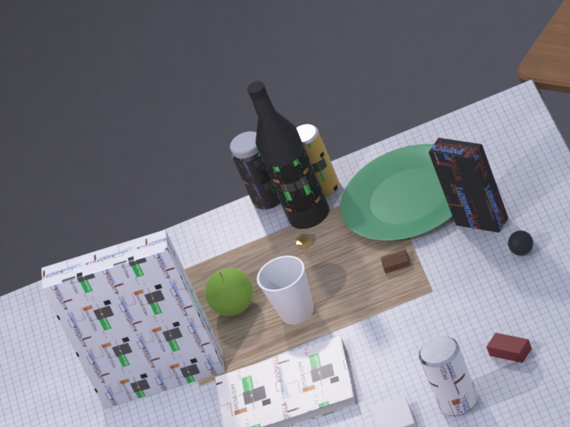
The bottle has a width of 0.08 m.
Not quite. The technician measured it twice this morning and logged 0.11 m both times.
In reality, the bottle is 0.11 m wide.
